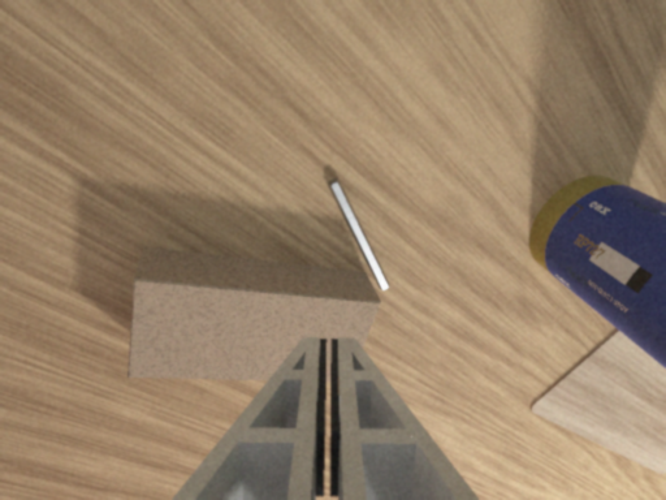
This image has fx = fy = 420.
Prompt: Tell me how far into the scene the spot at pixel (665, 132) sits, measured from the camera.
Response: 234 mm.

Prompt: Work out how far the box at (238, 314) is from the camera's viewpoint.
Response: 195 mm.

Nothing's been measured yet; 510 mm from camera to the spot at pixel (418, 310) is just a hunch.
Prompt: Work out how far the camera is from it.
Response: 260 mm.

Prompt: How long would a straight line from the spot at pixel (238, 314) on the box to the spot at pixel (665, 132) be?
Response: 253 mm.

